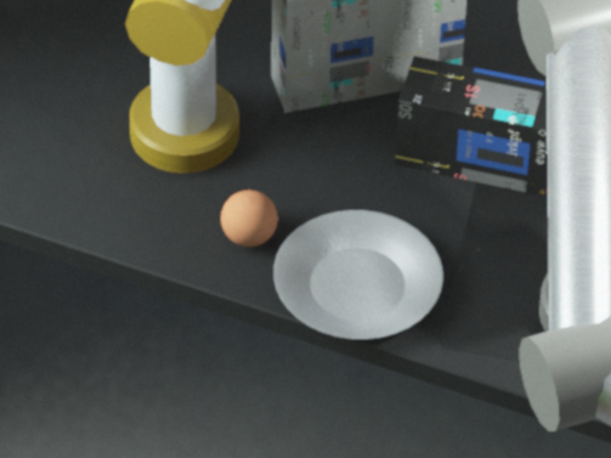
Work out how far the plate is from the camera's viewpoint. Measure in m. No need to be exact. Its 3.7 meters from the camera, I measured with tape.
3.7 meters
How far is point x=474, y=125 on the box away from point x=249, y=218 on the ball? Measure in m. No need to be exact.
0.3 meters
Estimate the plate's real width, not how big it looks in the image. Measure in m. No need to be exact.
0.2 meters
